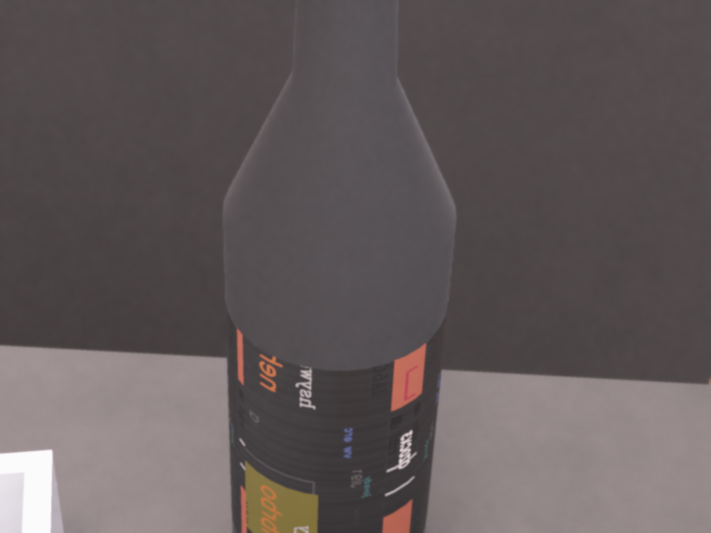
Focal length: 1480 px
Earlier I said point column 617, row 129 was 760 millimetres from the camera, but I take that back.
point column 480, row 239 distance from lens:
997 millimetres.
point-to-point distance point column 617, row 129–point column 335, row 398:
499 millimetres.
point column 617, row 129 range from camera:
934 millimetres.
